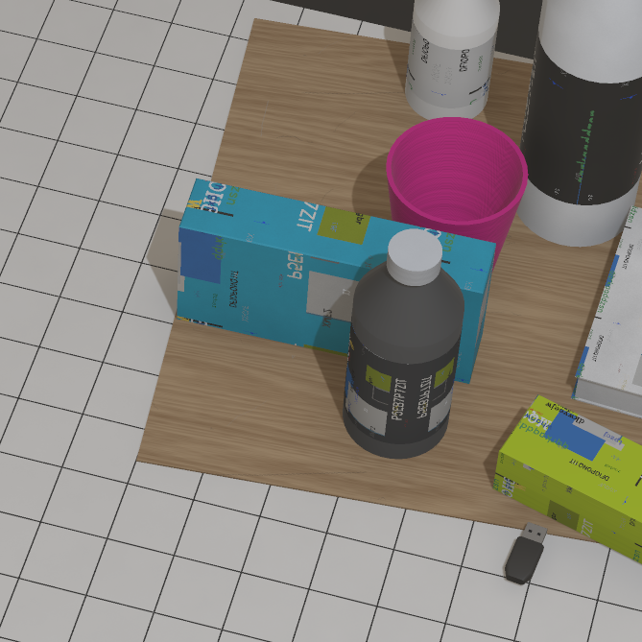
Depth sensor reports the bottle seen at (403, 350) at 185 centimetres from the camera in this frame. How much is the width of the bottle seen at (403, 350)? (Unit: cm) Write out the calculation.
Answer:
Depth = 185.0 cm (your figure)
Opposite edges: (350, 338), (458, 349)
Span in pixels = √((458 − 350)² + (349 − 338)²) = 109 px
Focal length ≈ 2990 px
Actual span = depth × span in pixels ÷ focal length = 185.0 × 109 ÷ 2990 = 6.7 cm
